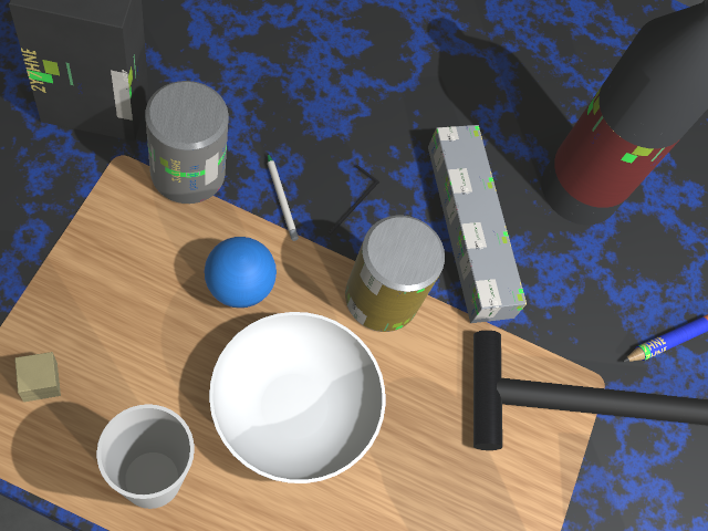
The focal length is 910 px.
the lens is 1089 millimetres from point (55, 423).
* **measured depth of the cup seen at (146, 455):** 1085 millimetres
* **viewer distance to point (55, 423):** 1089 millimetres
